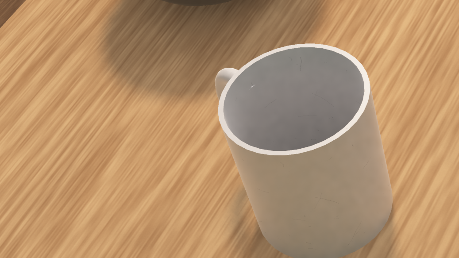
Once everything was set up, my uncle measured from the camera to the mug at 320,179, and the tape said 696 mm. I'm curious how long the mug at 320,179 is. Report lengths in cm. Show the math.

Distance from the camera = 69.6 cm, as given
Endpoints: (275, 49), (351, 252)
Apparent span = √((351 - 275)² + (252 - 49)²) = 217 px
Focal length ≈ 990 px
Physical span = distance from the camera × apparent span / focal length = 69.6 × 217 / 990 = 15.3 cm
